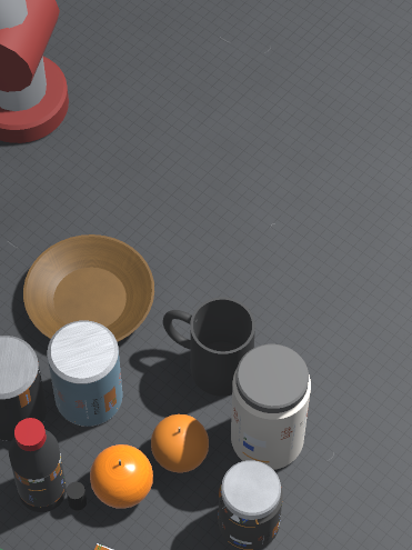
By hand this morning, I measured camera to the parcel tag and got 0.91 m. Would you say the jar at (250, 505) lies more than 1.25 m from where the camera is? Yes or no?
yes
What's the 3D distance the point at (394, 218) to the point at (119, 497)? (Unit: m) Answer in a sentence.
The direct distance between the point at (394, 218) and the point at (119, 497) works out to 0.48 m.
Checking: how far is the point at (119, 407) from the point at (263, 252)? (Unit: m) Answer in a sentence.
Between the point at (119, 407) and the point at (263, 252), the distance is 0.26 m.
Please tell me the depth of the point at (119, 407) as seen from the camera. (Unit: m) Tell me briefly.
The point at (119, 407) is at a depth of 1.69 m.
